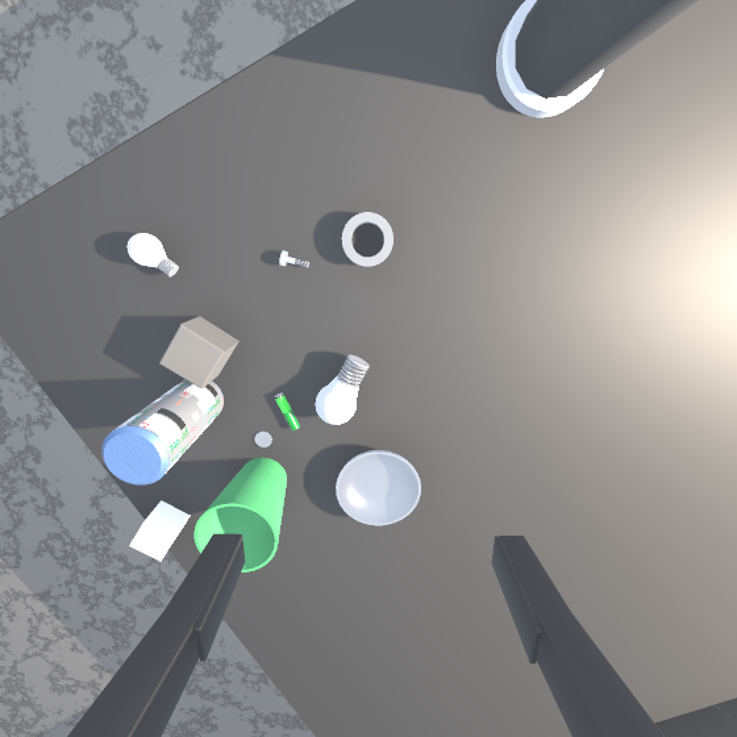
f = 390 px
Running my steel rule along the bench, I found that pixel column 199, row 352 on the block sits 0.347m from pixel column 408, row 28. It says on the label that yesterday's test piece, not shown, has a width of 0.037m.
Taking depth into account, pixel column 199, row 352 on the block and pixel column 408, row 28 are 0.347m apart.
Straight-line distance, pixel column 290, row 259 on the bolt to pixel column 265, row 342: 0.094m.
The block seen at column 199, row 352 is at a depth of 0.38m.
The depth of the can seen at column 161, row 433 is 0.319m.
